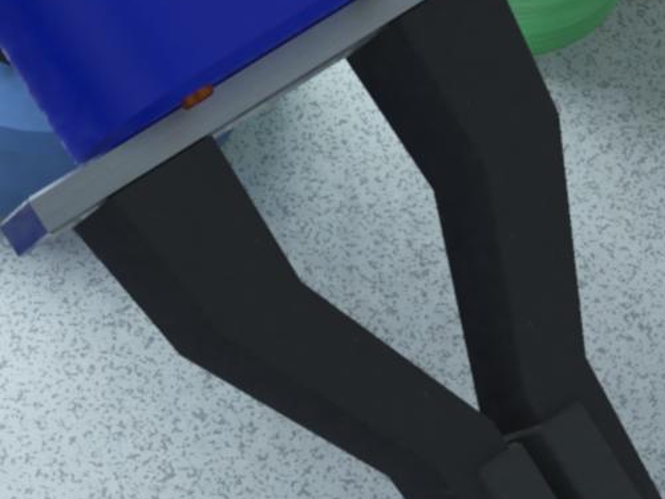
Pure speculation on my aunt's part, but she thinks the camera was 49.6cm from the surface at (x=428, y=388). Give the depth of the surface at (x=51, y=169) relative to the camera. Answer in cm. 70.2cm
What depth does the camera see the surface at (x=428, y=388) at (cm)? 40cm
